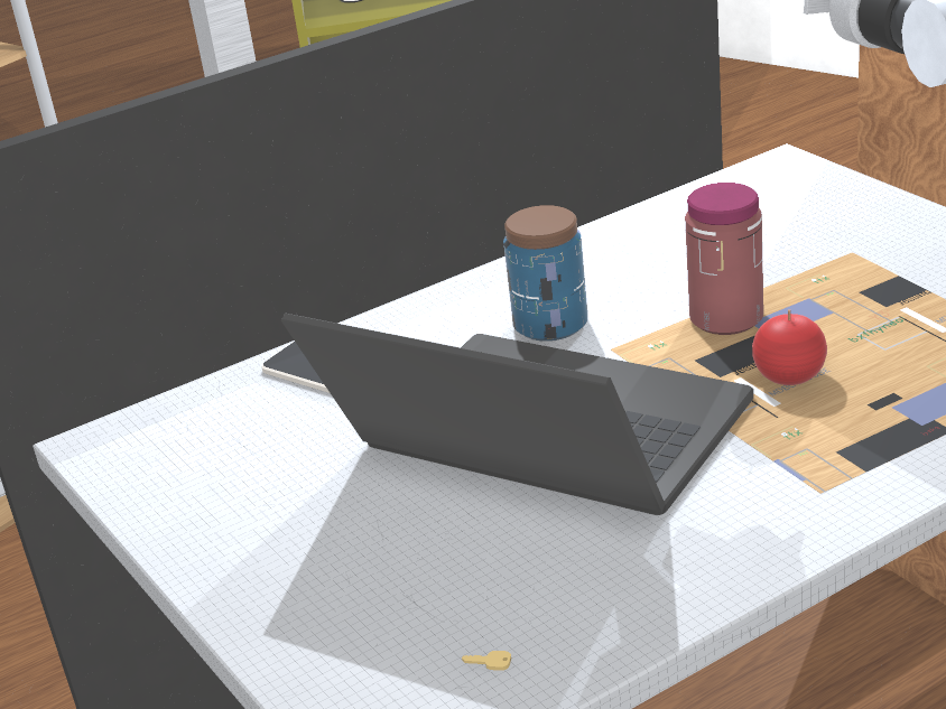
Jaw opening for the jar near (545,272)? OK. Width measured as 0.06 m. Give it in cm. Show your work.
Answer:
True size = 6.0 cm (given)
There's nothing to calculate: the width is 6.0 cm.
